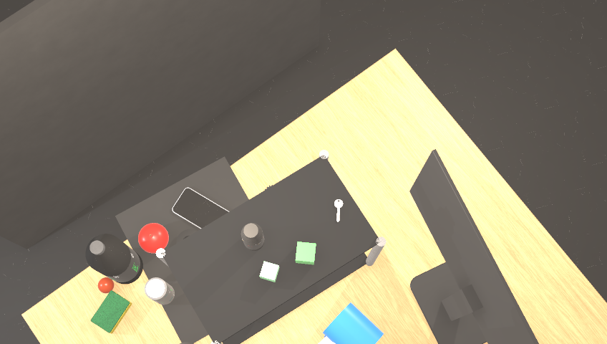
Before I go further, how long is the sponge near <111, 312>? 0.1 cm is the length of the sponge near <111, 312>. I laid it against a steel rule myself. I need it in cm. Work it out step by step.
0.1 cm can't be right, so I'll go by the picture.
Depth ≈ 204.3 cm
Edge pixels: (101, 327), (121, 296)
Size in pixels = sqrt((121 - 101)^2 + (327 - 296)^2) = 37 px
Focal length ≈ 830 px
Physical size = depth * size in pixels / focal length = 204.3 * 37 / 830 = 9.1 cm
